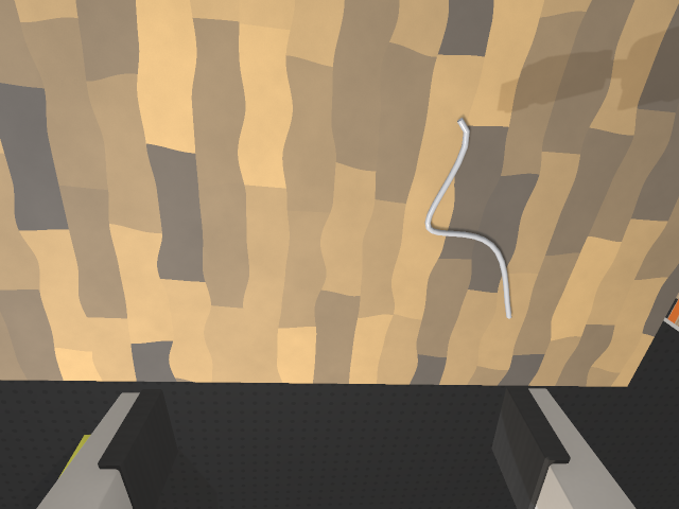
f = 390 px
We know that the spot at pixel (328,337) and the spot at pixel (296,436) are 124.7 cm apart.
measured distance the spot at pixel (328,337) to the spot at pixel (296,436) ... 124.7 cm
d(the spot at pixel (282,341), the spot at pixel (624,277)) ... 34.5 cm
